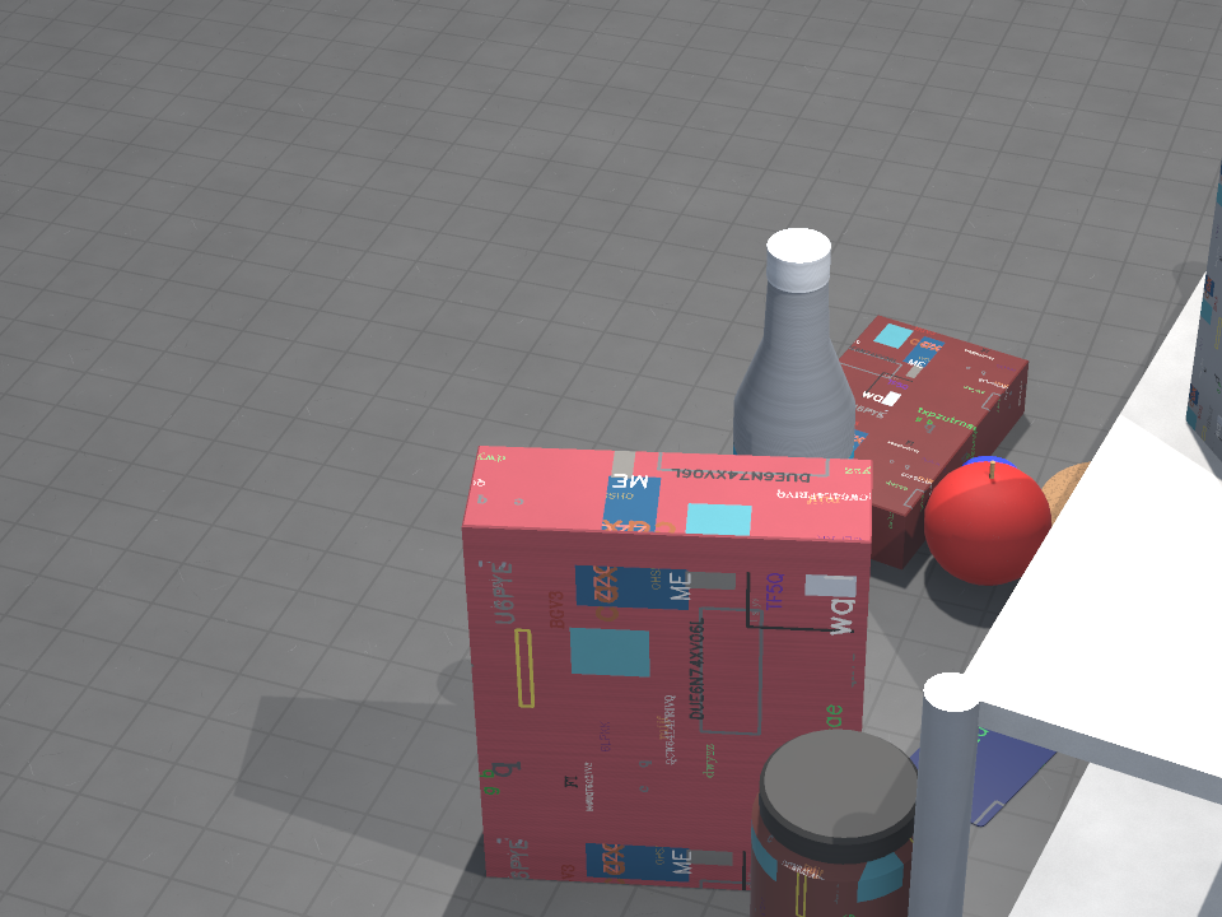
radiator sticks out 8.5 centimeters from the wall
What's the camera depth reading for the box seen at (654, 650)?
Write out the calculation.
Real span ≈ 17.1 cm
Endpoints: (471, 662), (863, 677)
Apparent span = sqrt((863 - 471)^2 + (677 - 662)^2) = 392 px
Focal length ≈ 2640 px
Distance = focal length * real span / apparent span = 2640 * 17.1 / 392 = 115.2 cm
